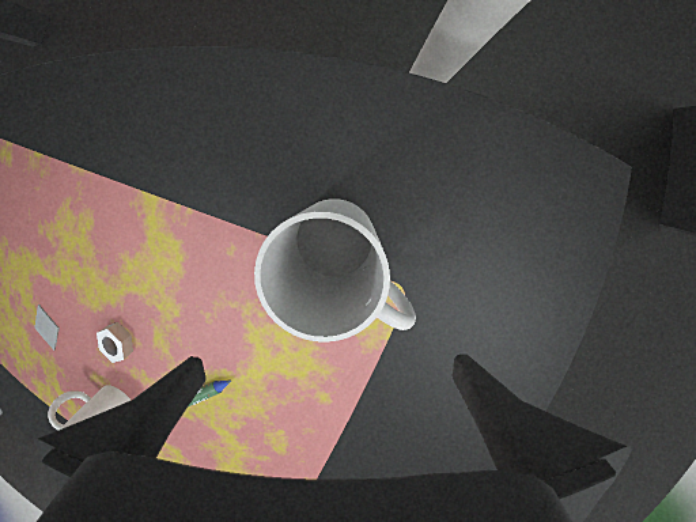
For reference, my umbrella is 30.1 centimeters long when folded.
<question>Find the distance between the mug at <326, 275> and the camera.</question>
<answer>Approx. 27.1 centimeters.</answer>
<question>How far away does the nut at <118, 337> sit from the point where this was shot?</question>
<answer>Approx. 27.9 centimeters.</answer>
